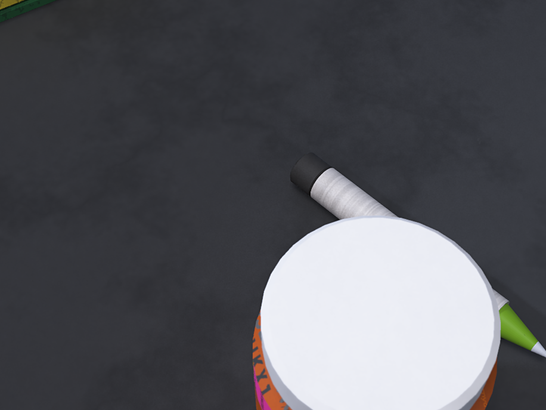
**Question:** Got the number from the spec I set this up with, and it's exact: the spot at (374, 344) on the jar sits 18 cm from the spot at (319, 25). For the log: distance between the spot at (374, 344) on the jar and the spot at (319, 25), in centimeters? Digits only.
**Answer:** 18

